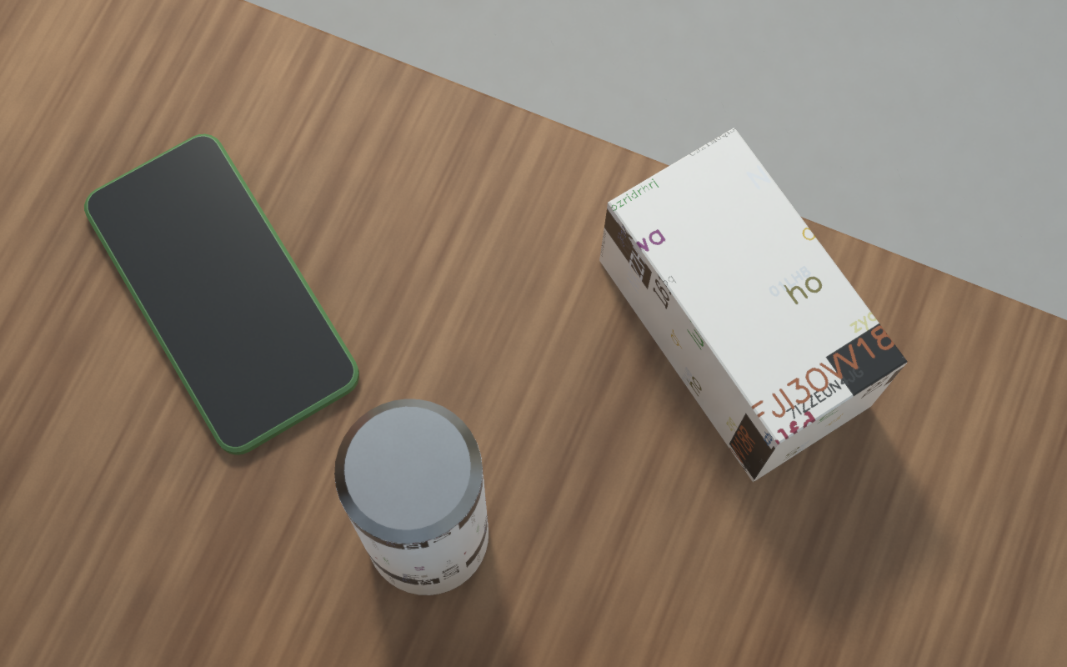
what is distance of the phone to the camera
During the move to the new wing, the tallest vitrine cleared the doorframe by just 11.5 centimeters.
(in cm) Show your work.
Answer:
True size ≈ 7.0 cm
Opposite edges: (153, 331), (288, 253)
Size in the image = sqrt((288 - 153)^2 + (331 - 253)^2) = 156 px
Focal length ≈ 1560 px
Distance = focal length * true size / size in the image = 1560 * 7.0 / 156 = 70.0 cm
